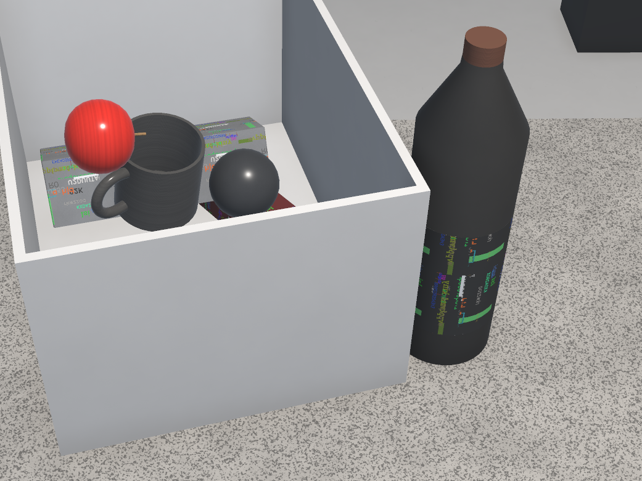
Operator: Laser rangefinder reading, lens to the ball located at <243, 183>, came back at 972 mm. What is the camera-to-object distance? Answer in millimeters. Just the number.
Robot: 972
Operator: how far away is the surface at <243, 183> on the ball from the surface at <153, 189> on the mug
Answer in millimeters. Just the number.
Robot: 87
